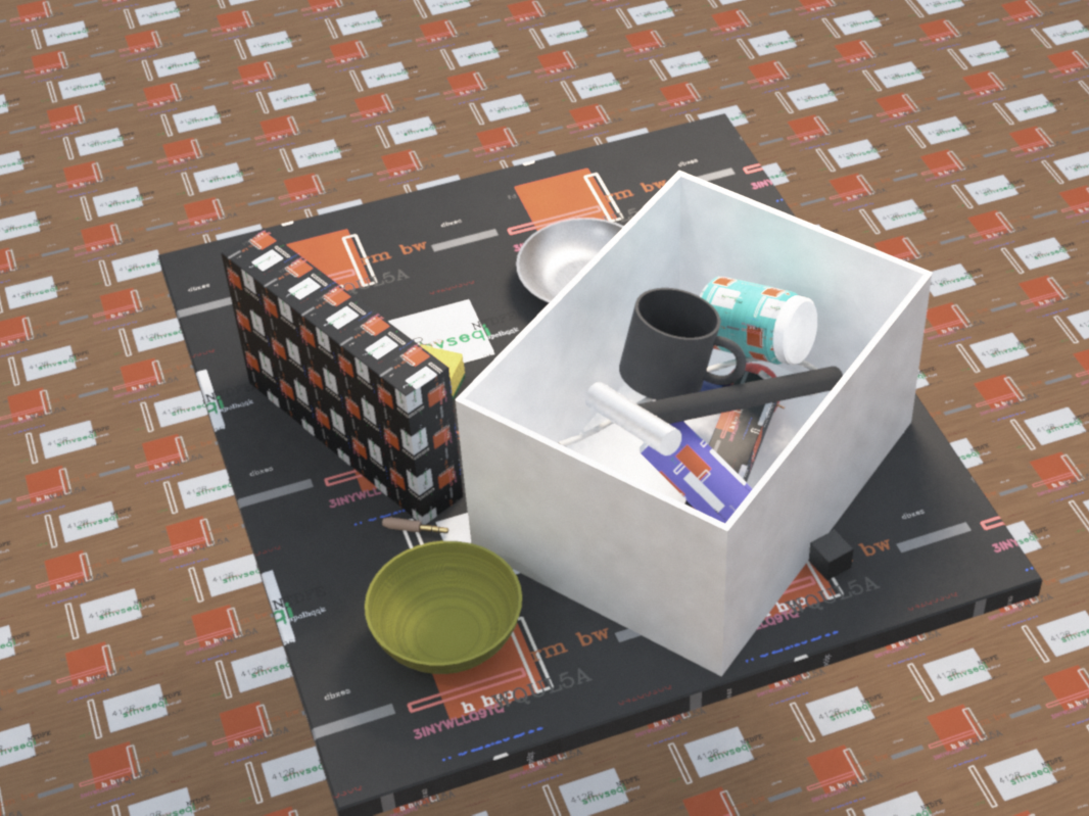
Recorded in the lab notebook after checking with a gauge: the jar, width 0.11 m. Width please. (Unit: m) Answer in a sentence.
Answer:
You said it's 0.11 m.
